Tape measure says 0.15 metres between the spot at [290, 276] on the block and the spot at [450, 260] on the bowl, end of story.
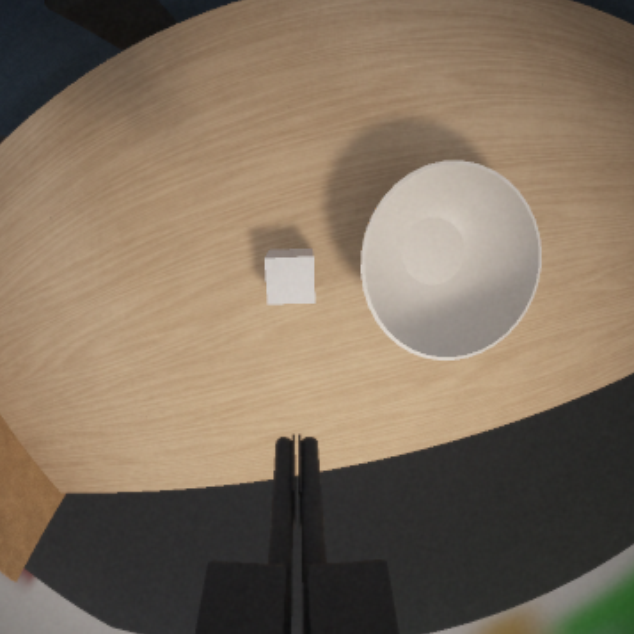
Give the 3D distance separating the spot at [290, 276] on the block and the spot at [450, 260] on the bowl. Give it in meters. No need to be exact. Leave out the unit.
0.15
